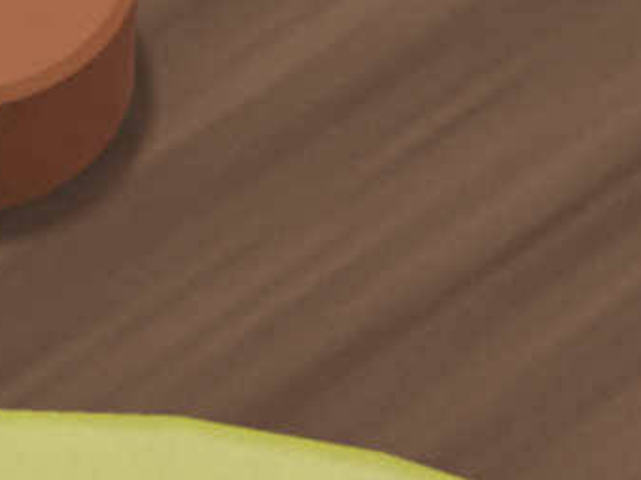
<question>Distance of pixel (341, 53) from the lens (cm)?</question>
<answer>70.3 cm</answer>
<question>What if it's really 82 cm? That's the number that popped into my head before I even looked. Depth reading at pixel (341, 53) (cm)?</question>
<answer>70.3 cm</answer>
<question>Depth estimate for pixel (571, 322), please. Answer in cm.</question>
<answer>68 cm</answer>
